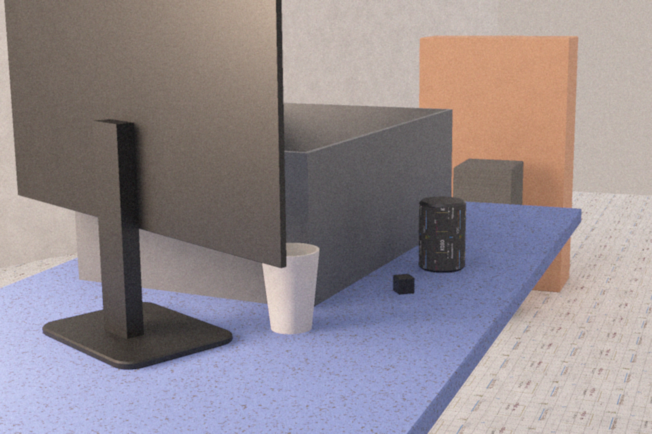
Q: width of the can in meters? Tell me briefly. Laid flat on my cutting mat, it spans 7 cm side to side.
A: The width of the can is 0.07 m.
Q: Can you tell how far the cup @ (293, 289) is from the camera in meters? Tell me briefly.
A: Relative to the camera, the cup @ (293, 289) sits at a depth of 1.32 m.
